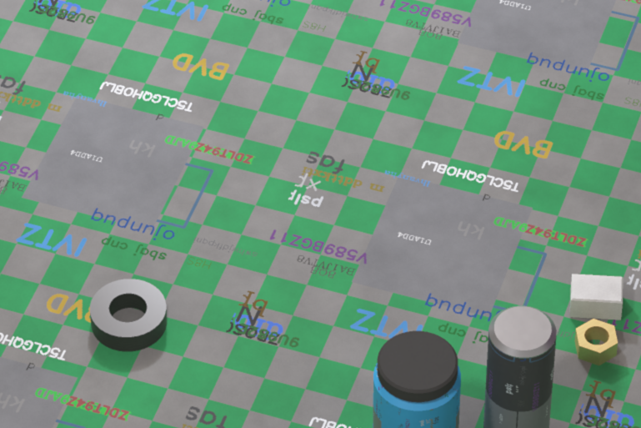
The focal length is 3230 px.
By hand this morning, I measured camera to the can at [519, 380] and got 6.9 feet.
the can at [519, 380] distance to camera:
6.9 feet.
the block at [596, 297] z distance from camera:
7.3 feet.
